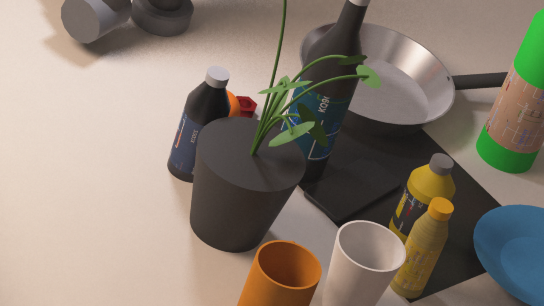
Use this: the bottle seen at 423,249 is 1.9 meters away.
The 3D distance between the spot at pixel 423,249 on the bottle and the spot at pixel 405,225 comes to 0.11 meters.
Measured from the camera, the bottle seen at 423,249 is 1.9 meters away.
